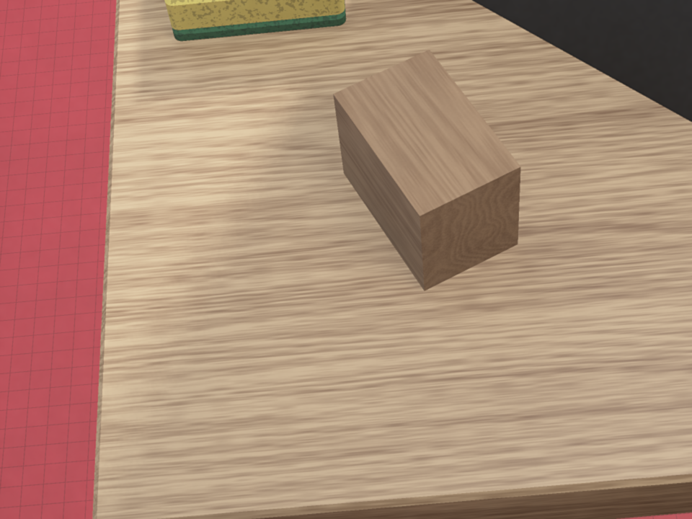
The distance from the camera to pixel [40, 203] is 57.1 inches.
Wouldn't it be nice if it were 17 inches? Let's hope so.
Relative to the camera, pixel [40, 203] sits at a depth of 57.1 inches.
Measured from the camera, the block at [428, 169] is 19.5 inches away.
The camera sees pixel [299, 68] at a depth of 23.2 inches.
